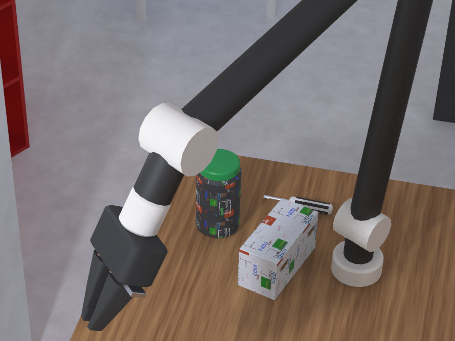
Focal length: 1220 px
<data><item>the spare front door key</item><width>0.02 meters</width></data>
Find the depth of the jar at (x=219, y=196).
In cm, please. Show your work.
Physical size ≈ 6.8 cm
Edges: (196, 192), (240, 194)
Apparent size = √((240 − 196)² + (194 − 192)²) = 44 px
Depth = focal length × physical size / apparent size = 1220 × 6.8 / 44 = 188.5 cm
